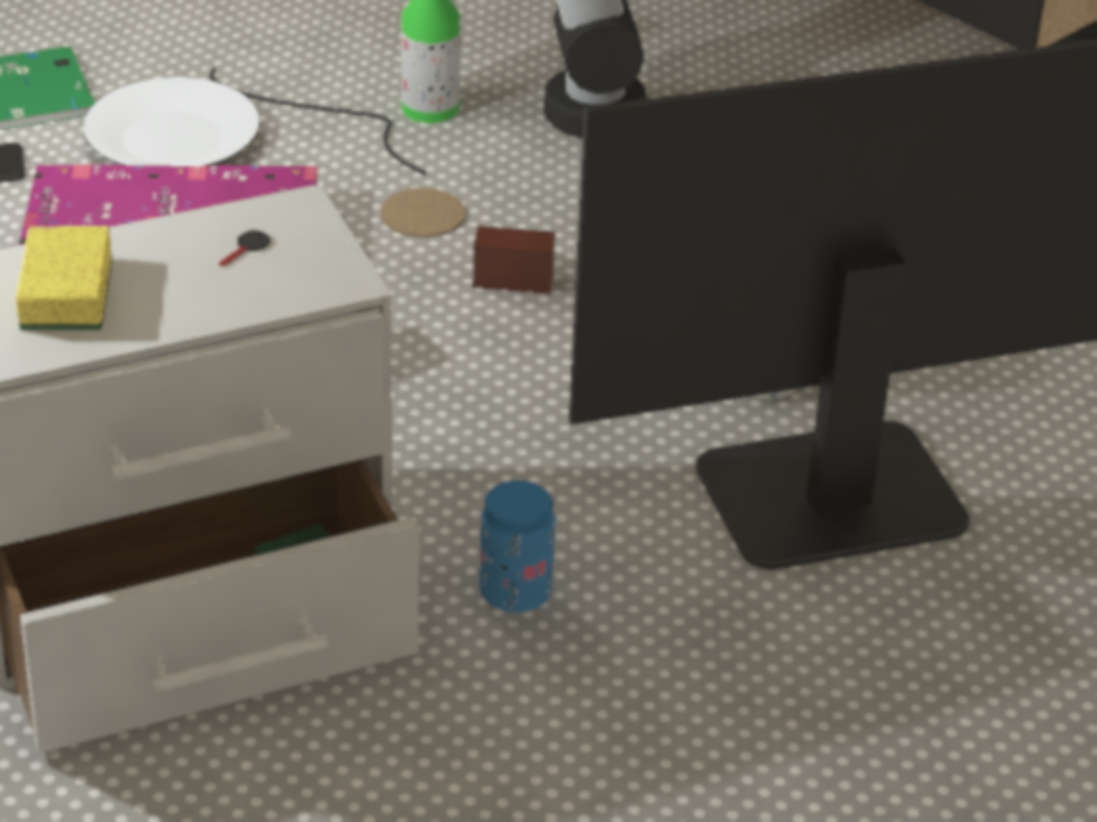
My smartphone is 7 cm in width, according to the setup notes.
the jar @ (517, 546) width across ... 6 cm
